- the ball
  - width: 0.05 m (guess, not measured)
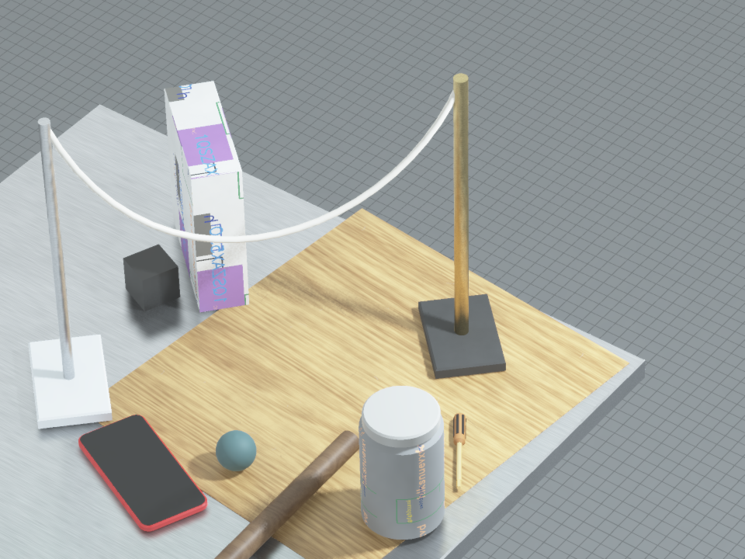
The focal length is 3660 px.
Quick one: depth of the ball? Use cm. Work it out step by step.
Actual size ≈ 4.1 cm
Opposite edges: (216, 450), (255, 450)
Size in the image = 255 - 216 = 39 px
Depth = focal length * actual size / size in the image = 3660 * 4.1 / 39 = 384.8 cm
